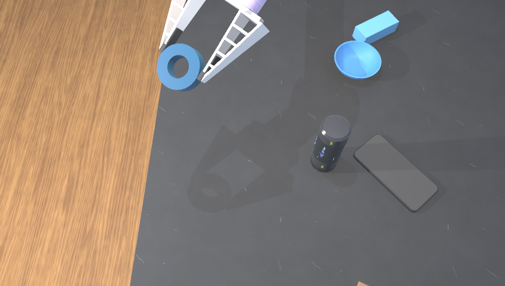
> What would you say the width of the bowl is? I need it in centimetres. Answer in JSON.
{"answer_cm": 9.8}
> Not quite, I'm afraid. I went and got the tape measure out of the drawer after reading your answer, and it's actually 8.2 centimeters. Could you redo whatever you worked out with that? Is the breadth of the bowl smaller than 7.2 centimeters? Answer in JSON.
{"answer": false}
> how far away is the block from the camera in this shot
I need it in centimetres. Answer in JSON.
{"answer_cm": 84.7}
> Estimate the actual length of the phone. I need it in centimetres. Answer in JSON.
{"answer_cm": 13.3}
